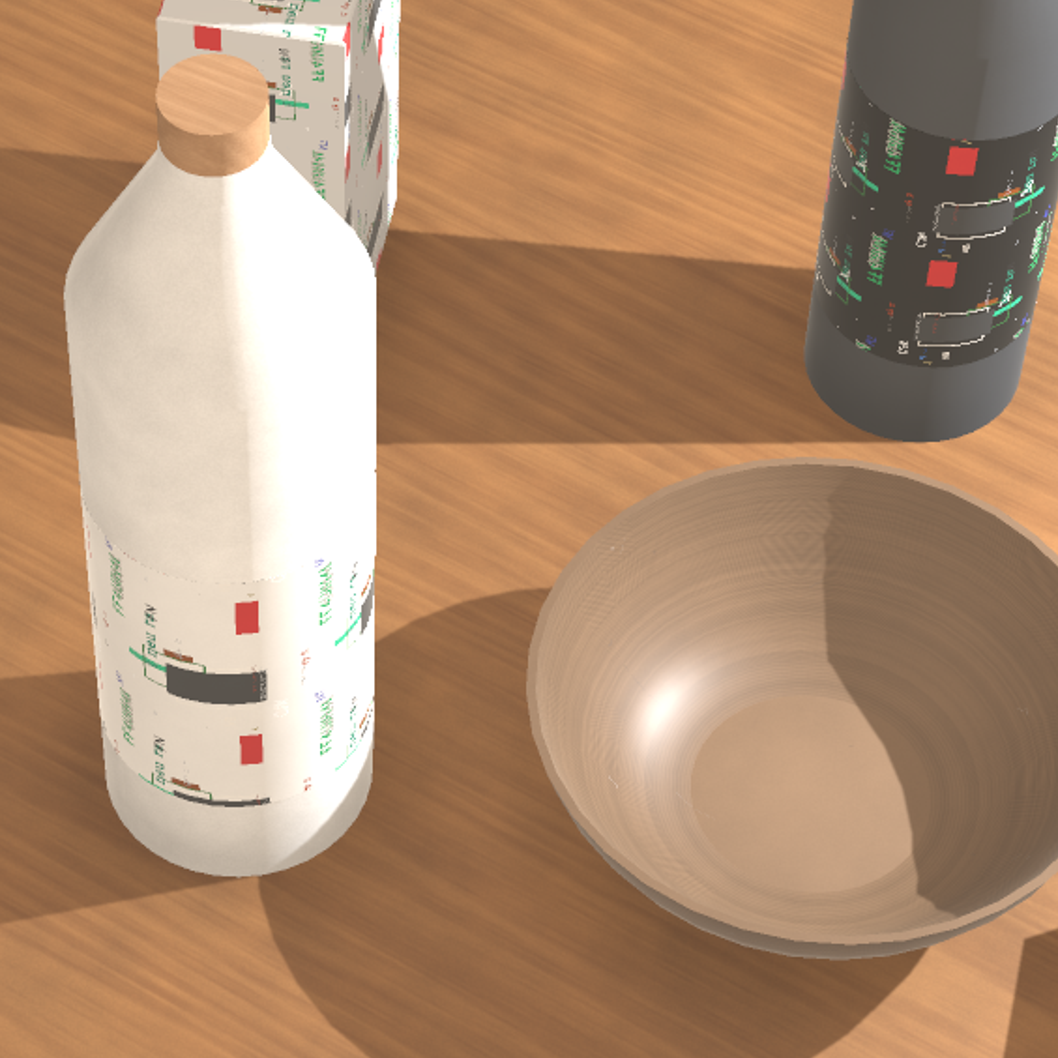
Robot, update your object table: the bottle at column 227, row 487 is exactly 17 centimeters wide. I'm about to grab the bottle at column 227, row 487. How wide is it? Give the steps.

True size = 17.0 cm (from the question)
Answer: 17.0 cm
